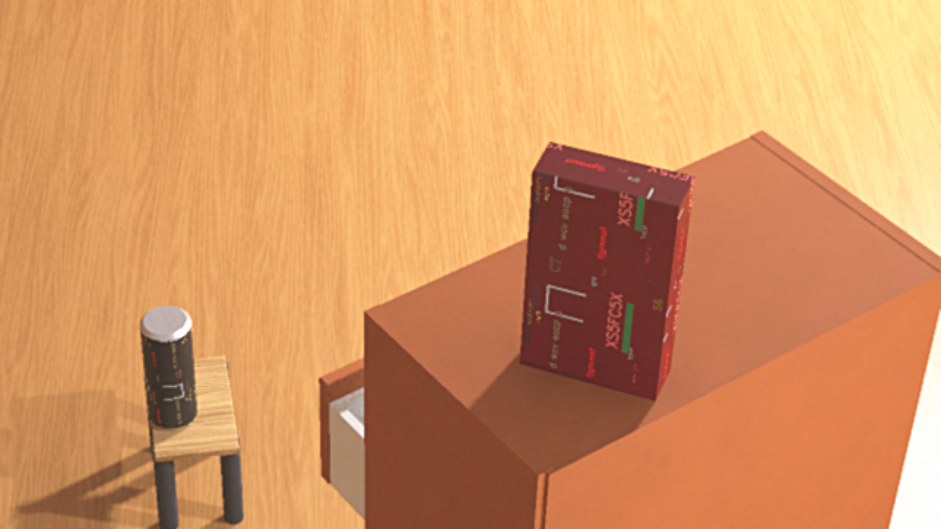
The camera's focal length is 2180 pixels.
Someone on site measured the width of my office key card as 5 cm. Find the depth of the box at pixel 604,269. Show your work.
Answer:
Real size ~ 10.6 cm
Edges: (526, 261), (681, 281)
Size in the image = sqrt((681 - 526)**2 + (281 - 261)**2) = 156 px
Distance = focal length * real size / size in the image = 2180 * 10.6 / 156 = 148.1 cm
